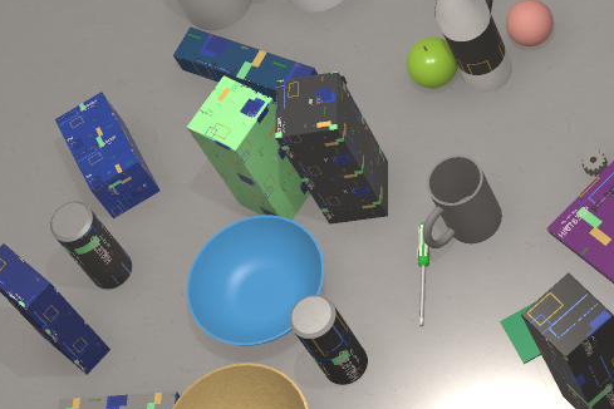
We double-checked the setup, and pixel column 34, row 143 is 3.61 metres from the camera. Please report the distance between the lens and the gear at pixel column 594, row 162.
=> 3.27 metres.
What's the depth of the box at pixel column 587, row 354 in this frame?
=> 2.87 metres.
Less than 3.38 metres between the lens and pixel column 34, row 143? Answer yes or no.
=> No.
